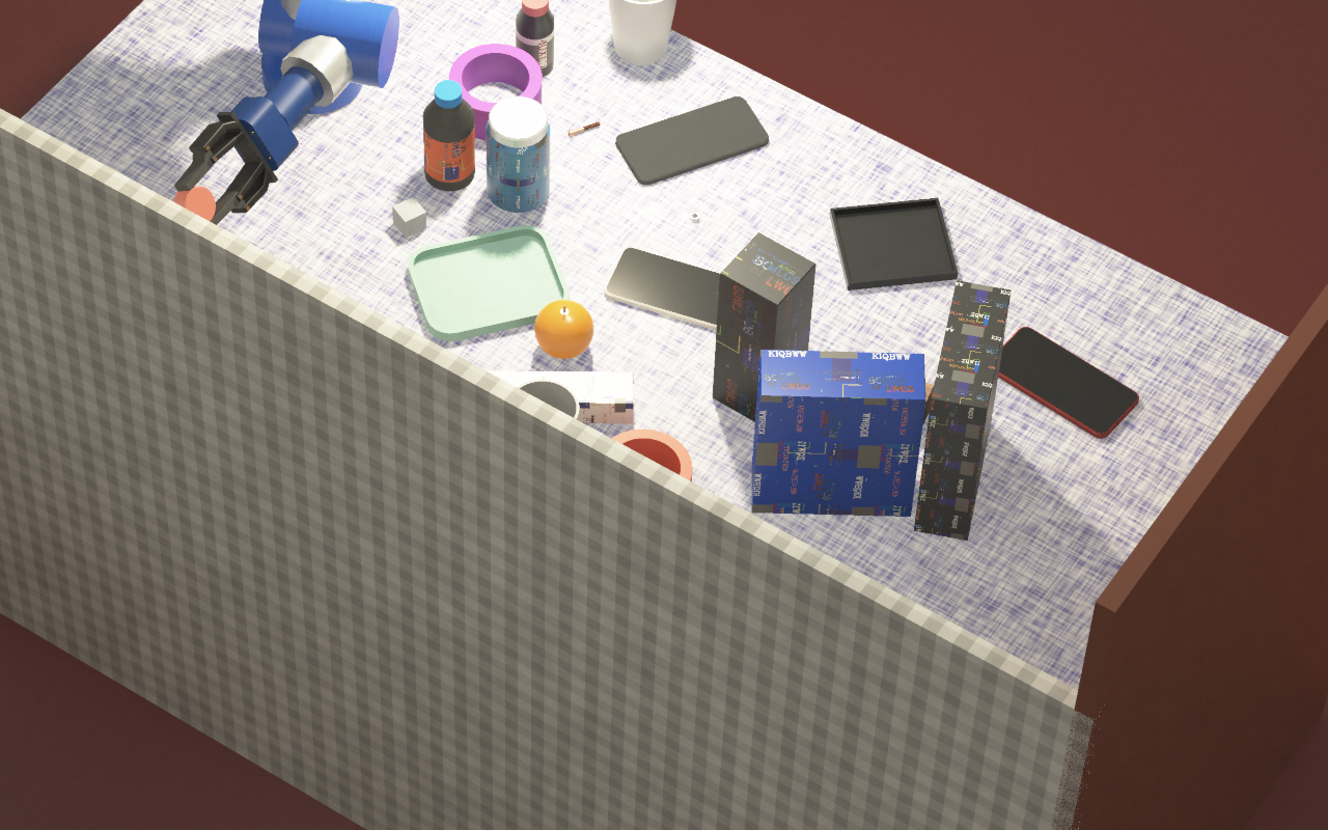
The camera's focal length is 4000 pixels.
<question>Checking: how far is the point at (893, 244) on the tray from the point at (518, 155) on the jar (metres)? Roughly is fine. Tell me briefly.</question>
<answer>About 0.4 metres apart.</answer>
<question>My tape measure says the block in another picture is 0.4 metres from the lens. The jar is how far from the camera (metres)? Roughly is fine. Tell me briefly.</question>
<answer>It's 4.3 metres away.</answer>
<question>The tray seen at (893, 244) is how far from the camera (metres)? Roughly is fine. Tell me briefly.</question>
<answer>Looks like 4.4 metres.</answer>
